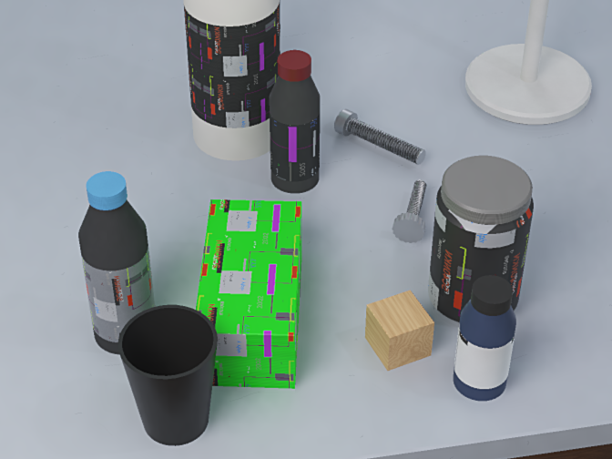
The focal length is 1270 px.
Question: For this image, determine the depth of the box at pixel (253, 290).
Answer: I'd say 1.01 m.

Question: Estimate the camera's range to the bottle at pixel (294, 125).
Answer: Around 1.13 m.

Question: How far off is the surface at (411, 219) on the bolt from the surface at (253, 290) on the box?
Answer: Straight line: 0.19 m.

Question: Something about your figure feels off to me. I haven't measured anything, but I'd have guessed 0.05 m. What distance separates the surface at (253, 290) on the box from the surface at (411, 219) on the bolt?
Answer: It's about 0.19 m.

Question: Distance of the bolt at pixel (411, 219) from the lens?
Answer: That's 1.12 m.

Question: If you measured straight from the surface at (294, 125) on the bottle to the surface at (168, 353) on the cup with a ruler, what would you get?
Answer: About 0.26 m apart.

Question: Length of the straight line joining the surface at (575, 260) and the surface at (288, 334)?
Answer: Close to 0.3 m.

